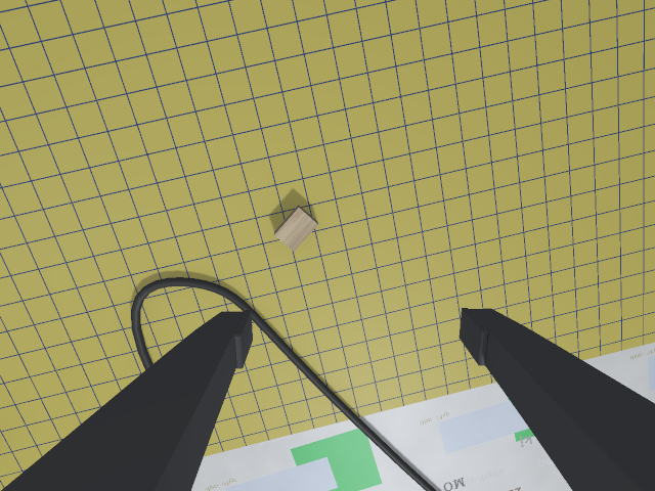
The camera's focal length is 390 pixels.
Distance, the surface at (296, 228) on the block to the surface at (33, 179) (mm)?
181 millimeters
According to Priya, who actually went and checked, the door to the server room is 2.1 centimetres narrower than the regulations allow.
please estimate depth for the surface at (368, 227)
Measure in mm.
297 millimeters
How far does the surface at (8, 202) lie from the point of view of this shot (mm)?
269 millimeters
